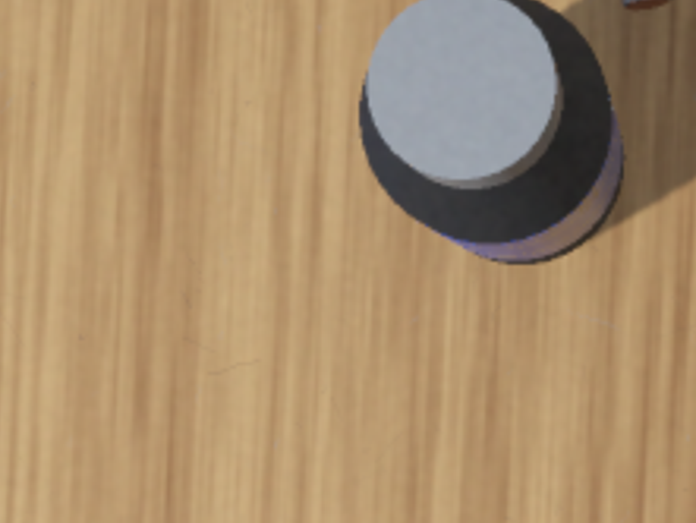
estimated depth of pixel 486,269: 35.1 cm
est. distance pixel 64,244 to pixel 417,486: 9.3 cm
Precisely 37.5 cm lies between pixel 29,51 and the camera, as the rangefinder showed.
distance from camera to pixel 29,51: 37.5 cm
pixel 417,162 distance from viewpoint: 26.1 cm
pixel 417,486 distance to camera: 35.1 cm
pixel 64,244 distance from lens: 37 cm
